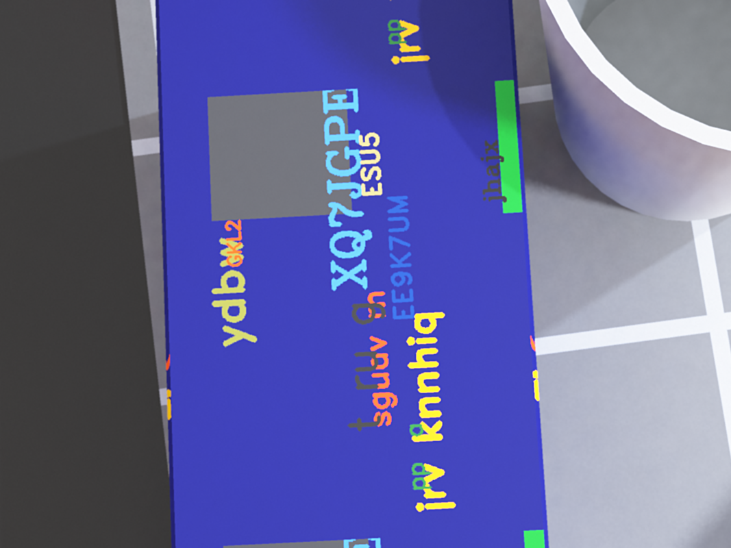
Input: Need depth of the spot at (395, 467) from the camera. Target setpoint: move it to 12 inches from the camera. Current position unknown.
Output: 12.1 inches.
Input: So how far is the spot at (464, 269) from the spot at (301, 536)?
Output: 2.1 inches.
